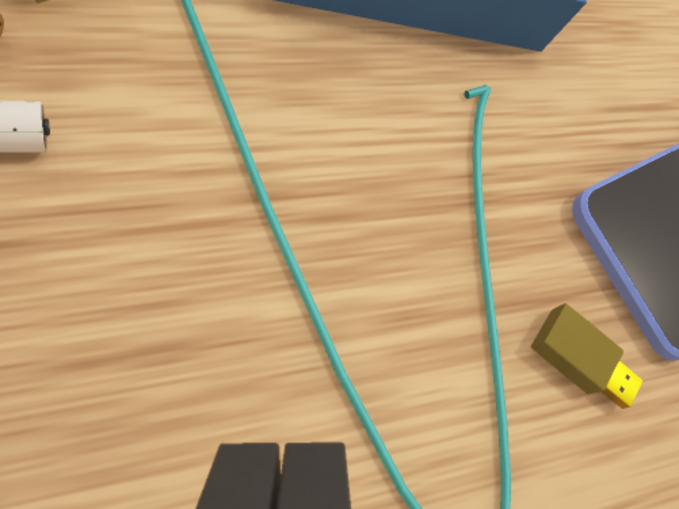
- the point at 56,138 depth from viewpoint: 20.6 centimeters.
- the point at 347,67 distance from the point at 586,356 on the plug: 13.2 centimeters.
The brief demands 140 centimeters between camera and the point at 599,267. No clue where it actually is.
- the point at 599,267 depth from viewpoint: 25.1 centimeters.
